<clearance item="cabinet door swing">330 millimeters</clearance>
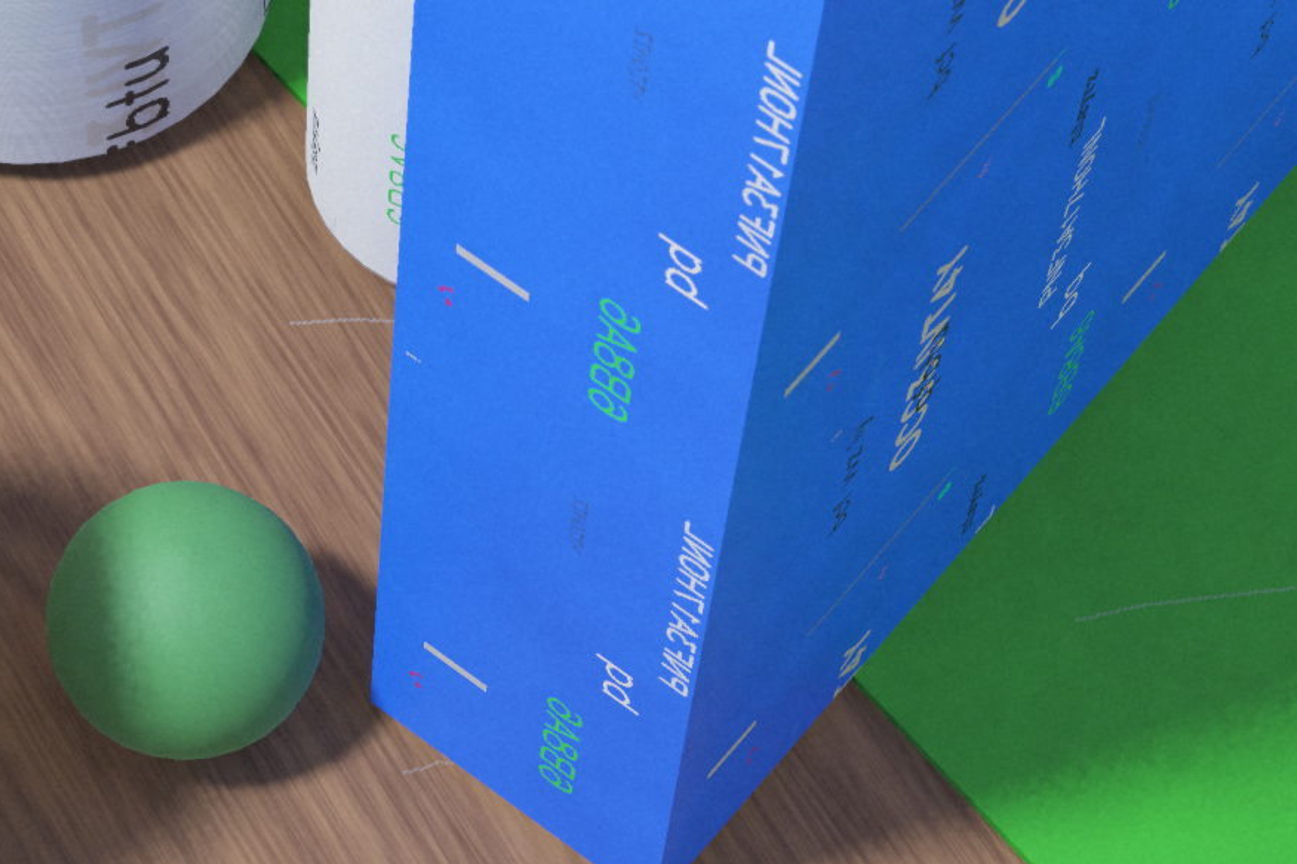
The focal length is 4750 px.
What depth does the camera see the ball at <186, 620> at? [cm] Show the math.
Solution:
Actual span ≈ 4.0 cm
Edge pixels: (46, 620), (323, 620)
Apparent span = 323 - 46 = 277 px
Distance = focal length × actual span / apparent span = 4750 × 4.0 / 277 = 68.6 cm
